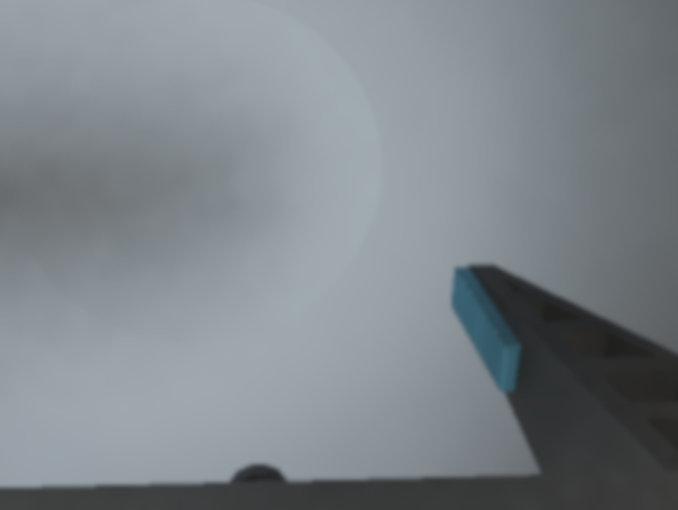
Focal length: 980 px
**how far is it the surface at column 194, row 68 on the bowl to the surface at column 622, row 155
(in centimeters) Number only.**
7.6

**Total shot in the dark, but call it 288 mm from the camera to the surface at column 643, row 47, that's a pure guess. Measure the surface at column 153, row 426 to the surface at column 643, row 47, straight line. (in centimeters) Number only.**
11.7

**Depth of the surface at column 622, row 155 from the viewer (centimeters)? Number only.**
17.5

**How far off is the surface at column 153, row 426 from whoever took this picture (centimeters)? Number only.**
20.3

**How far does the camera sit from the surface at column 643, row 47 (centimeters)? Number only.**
16.2

